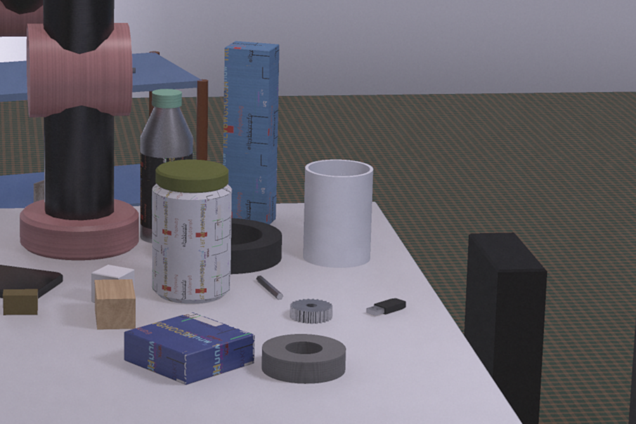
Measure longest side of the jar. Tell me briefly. Maybe 0.13 metres.
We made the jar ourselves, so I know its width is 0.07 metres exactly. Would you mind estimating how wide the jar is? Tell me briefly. 0.07 metres wide.
